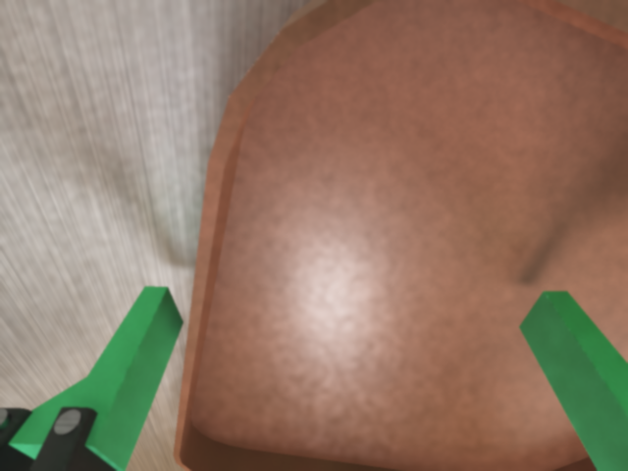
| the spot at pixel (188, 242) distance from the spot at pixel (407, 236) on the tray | 6.8 centimetres |
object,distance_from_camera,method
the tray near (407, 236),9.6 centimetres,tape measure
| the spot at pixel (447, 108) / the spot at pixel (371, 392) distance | 13.6 centimetres |
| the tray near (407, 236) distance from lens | 9.6 centimetres |
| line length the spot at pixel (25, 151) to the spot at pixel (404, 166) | 9.8 centimetres |
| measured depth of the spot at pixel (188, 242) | 10.4 centimetres |
